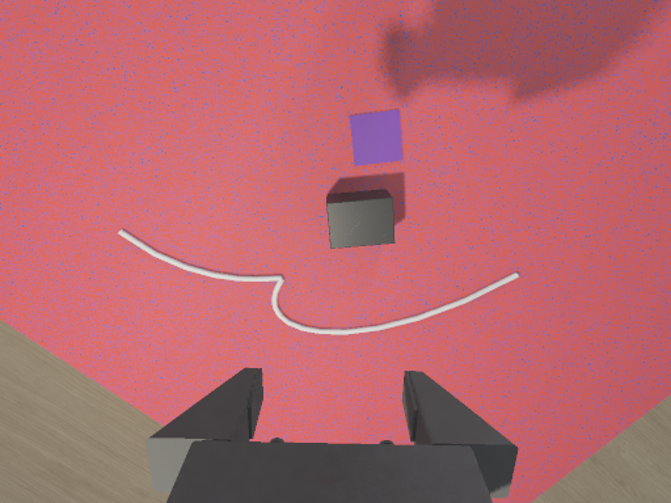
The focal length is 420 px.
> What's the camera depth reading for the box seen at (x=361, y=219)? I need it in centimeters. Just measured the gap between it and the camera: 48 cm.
The depth is 48 cm.
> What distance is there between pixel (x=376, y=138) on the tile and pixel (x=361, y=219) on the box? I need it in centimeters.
10.8 cm
